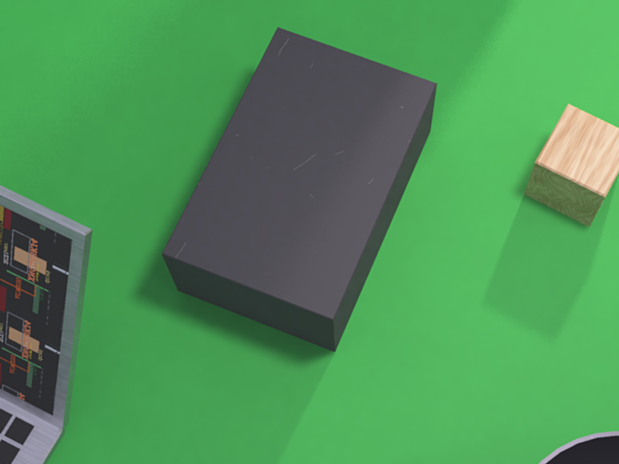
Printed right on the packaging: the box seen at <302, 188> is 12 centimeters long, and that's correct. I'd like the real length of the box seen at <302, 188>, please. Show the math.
Physical size = 12.0 cm (as stated)
No estimate is needed, so the answer is 12.0 cm.
